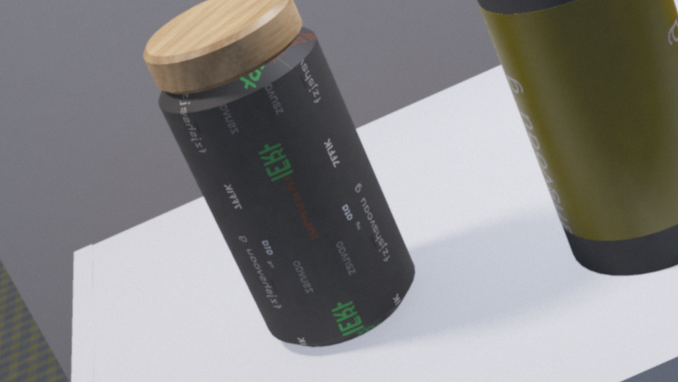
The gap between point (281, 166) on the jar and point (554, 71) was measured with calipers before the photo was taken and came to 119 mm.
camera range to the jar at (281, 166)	598 mm
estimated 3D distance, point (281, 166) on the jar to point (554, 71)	119 mm
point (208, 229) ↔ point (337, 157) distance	209 mm
